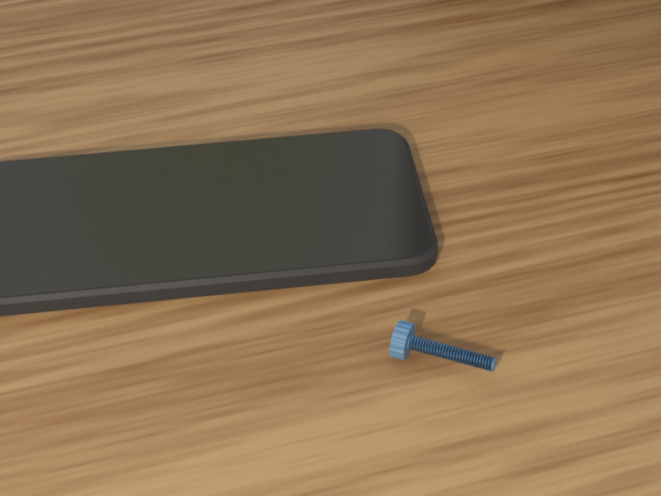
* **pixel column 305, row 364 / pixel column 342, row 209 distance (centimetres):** 6.9
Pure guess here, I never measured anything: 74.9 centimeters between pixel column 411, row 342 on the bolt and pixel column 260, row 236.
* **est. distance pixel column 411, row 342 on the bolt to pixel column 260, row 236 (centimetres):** 7.1
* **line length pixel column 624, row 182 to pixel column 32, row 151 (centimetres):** 22.3
